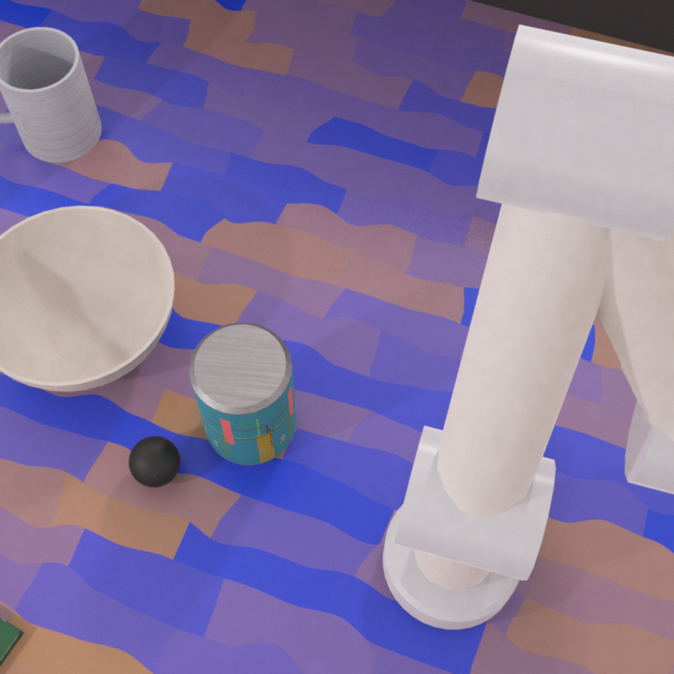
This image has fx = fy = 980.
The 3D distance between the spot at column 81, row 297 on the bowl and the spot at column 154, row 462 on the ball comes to 0.187 metres.
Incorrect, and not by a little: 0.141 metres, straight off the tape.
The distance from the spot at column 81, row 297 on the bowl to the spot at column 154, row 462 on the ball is 0.141 metres.
